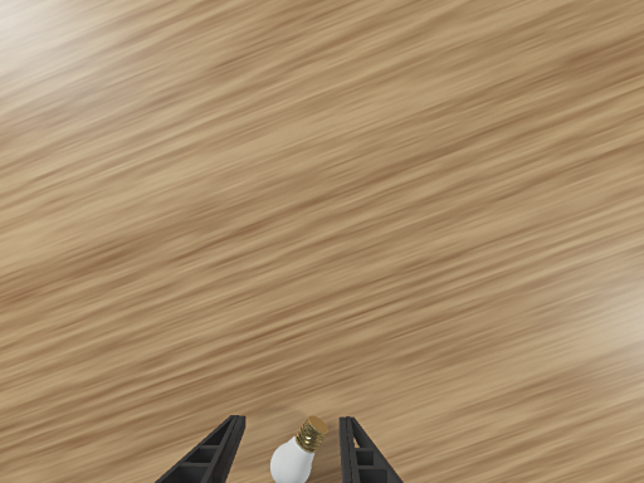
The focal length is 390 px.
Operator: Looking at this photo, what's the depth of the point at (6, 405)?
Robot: Around 28.9 centimetres
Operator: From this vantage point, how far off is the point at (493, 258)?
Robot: Around 27.1 centimetres
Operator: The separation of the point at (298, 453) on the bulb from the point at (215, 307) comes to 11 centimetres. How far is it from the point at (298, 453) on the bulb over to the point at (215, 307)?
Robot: 11 centimetres
